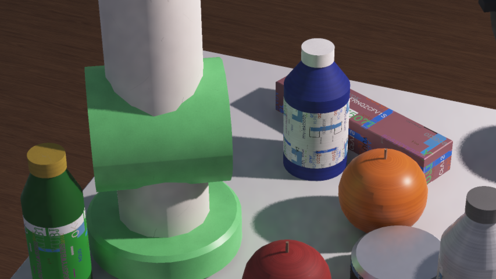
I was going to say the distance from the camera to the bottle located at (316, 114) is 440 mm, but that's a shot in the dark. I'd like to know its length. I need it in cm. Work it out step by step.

Distance from the camera ≈ 119.5 cm
Endpoints: (315, 181), (317, 38)
Size in the image = √((317 - 315)² + (181 - 38)²) = 143 px
Focal length ≈ 1290 px
Actual size = distance from the camera · size in the image / focal length = 119.5 · 143 / 1290 = 13.2 cm
